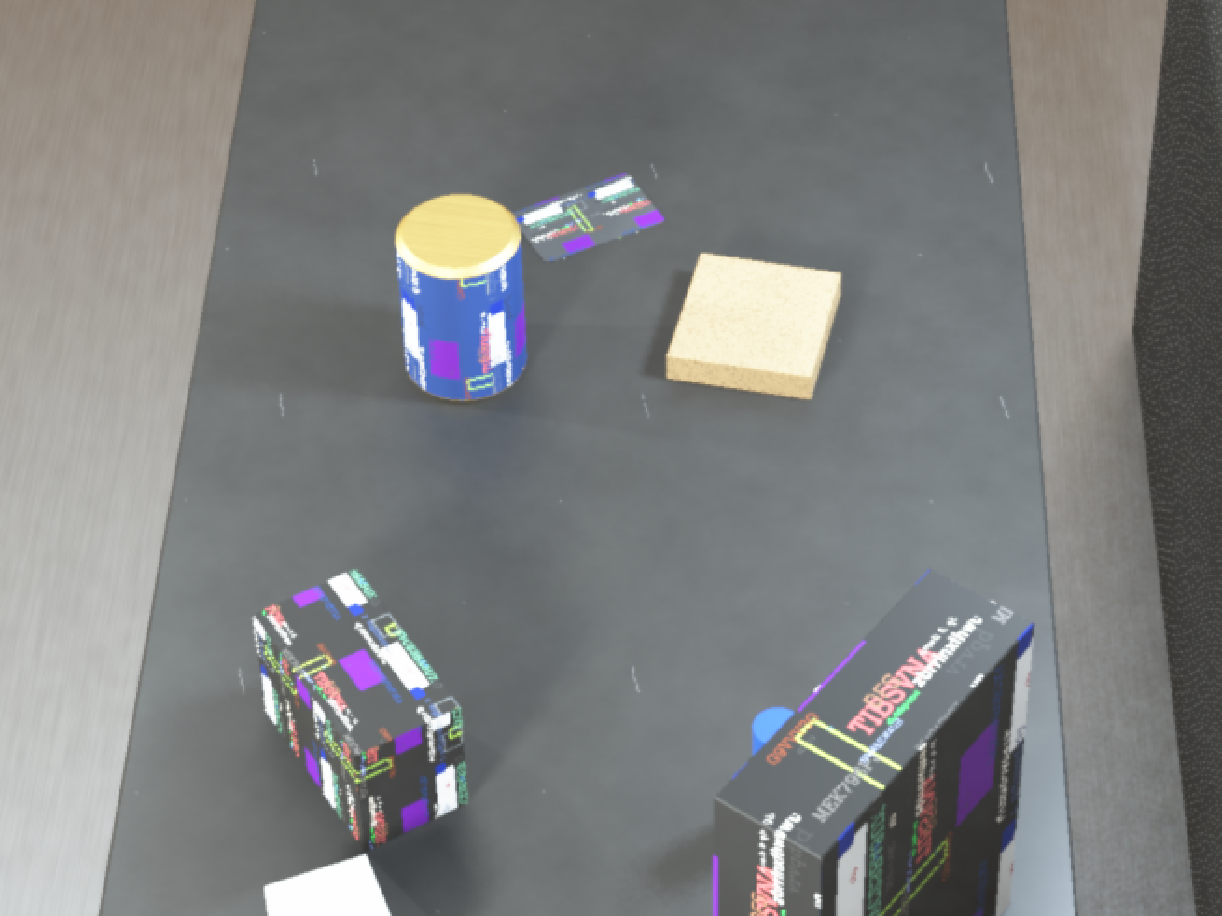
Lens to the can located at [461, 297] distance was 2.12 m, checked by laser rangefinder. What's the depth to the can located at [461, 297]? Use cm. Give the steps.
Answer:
Distance ≈ 212.0 cm (as stated)
No estimate is needed, so the answer is 212.0 cm.
